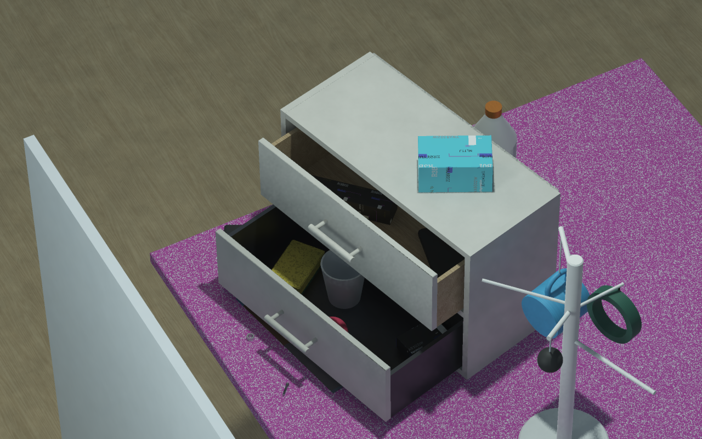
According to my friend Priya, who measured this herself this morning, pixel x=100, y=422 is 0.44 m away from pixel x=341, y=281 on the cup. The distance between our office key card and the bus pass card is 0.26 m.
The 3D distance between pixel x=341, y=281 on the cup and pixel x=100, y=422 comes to 0.44 m.
